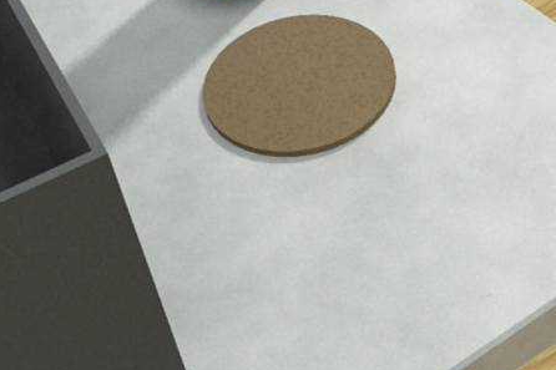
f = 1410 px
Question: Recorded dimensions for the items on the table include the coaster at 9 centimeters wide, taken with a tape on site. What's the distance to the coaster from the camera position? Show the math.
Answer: True size ≈ 9.0 cm (given)
Opposite edges: (203, 101), (394, 70)
Apparent size = √((394 − 203)² + (101 − 70)²) = 193 px
Depth = focal length × true size / apparent size = 1410 × 9.0 / 193 = 65.8 cm
